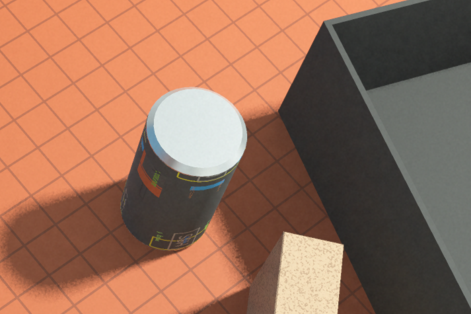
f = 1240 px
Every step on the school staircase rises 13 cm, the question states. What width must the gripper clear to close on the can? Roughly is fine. 6 cm.
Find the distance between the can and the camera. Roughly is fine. 78 cm.
